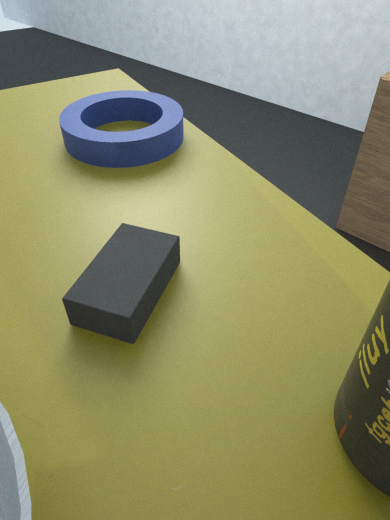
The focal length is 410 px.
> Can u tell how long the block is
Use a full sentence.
The overall length of the block works out to 7.2 cm.
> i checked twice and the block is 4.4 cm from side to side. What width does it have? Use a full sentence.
The span of the block from edge to edge is 4.4 cm.
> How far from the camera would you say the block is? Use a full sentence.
The depth of the block is 22.5 cm.
